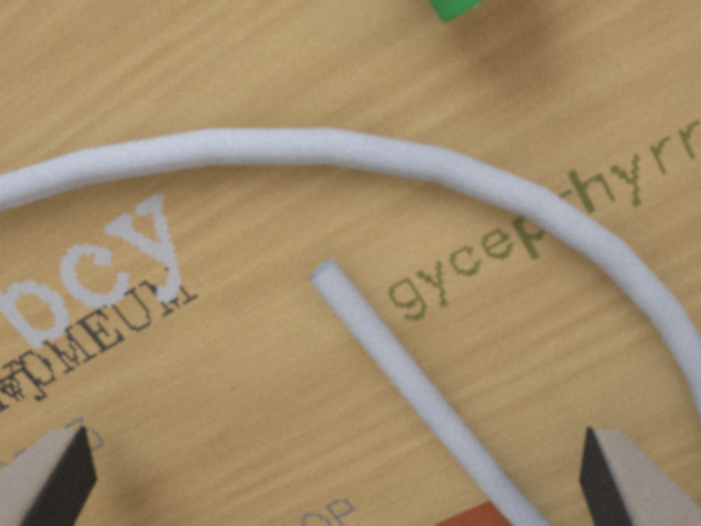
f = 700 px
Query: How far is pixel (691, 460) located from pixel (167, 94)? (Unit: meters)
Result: 0.128 m.
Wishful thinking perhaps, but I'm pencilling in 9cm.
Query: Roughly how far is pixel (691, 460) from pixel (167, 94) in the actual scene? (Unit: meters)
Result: 0.128 m.
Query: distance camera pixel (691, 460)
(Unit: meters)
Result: 0.146 m.
